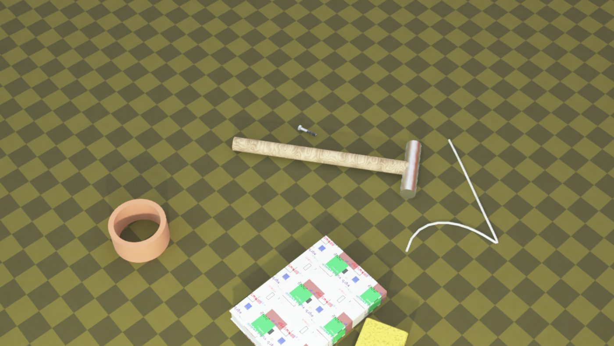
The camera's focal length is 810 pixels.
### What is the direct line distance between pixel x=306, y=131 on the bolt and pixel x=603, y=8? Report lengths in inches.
28 inches

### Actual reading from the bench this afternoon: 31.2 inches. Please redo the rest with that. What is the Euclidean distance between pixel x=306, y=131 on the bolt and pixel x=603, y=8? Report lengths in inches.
31.2 inches

